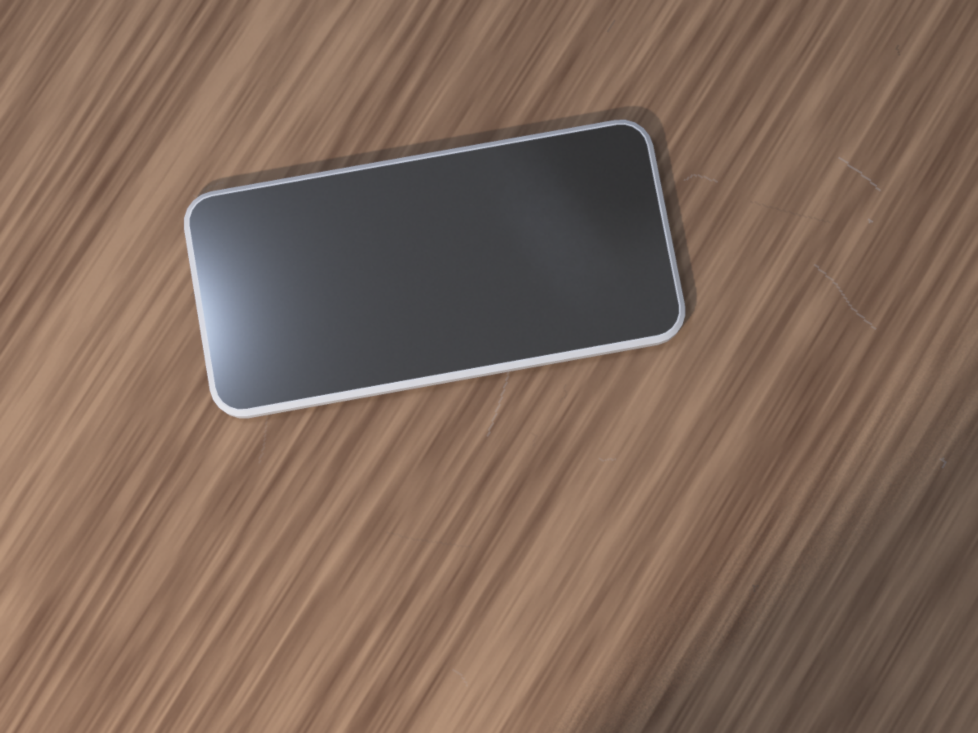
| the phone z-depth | 58 cm |
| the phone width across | 7 cm |
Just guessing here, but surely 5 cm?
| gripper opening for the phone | 7 cm |
